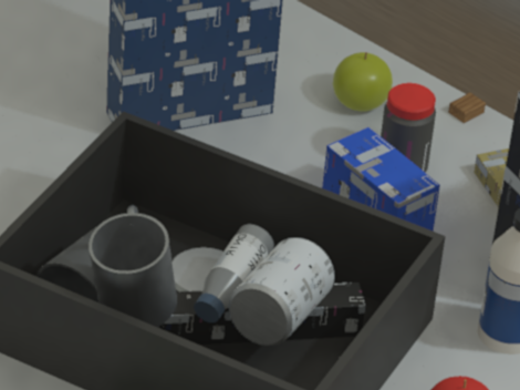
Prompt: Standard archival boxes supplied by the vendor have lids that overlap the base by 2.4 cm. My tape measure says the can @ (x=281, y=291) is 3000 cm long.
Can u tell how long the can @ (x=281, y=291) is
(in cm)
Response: It looks closer to 12 cm, so I'd double-check that 3000 cm.

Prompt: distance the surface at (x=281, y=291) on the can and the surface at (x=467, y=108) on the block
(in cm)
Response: That's roughly 54 cm.

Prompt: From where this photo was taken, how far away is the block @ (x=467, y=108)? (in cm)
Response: 297 cm, roughly.

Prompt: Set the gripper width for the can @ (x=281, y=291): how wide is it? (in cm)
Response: 7 cm or so.

